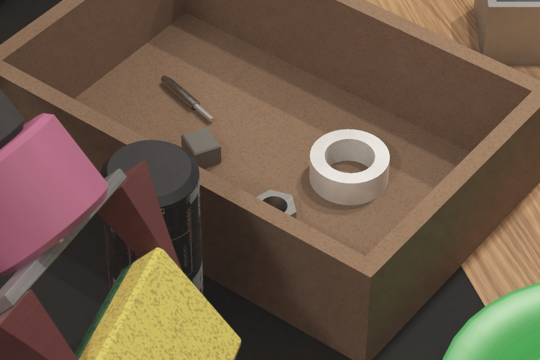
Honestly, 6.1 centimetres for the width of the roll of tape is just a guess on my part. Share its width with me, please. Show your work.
Distance: about 107.5 cm
Edges: (309, 167), (388, 167)
Span in the image = 388 - 309 = 79 px
Focal length: about 1710 px
Physical span = distance * span in the image / focal length = 107.5 * 79 / 1710 = 5.0 cm
